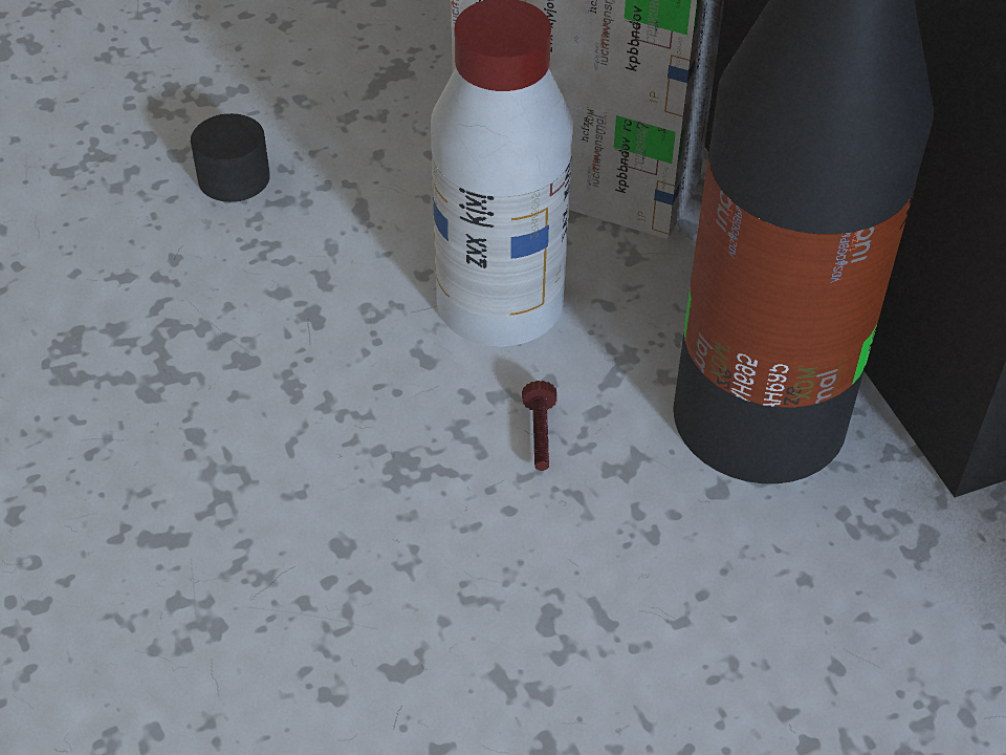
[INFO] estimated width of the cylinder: 0.03 m.
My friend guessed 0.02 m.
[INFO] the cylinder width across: 0.03 m.
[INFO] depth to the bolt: 0.54 m.
